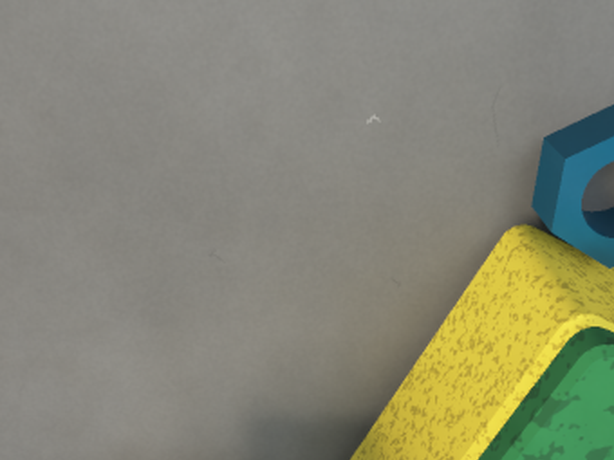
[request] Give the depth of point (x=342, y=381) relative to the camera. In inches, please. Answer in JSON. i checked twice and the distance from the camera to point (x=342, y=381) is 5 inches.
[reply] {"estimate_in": 5}
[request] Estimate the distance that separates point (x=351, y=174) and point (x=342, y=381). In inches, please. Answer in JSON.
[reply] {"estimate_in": 1.3}
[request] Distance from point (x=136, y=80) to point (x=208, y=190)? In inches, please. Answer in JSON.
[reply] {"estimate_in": 0.7}
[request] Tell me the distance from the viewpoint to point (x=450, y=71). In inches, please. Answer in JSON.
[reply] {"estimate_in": 4.3}
